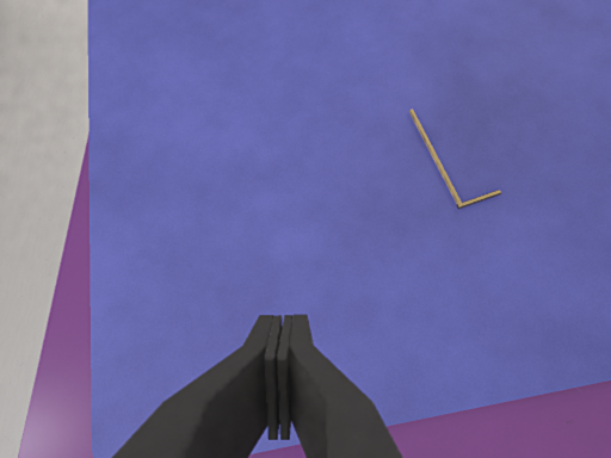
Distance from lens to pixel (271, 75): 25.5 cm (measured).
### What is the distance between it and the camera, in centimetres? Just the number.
25.5

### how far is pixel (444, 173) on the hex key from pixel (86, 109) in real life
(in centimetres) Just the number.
140.4

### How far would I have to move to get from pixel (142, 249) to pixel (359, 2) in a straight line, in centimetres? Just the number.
21.5

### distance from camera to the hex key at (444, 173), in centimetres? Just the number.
22.2

